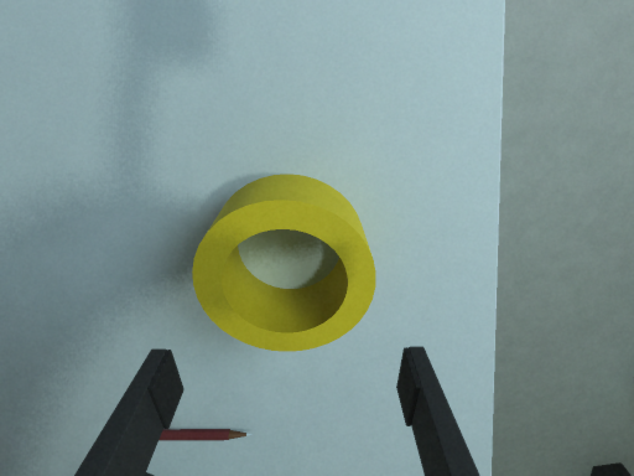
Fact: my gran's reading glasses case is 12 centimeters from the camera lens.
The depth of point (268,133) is 19.9 centimeters.
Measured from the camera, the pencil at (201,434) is 32.8 centimeters away.
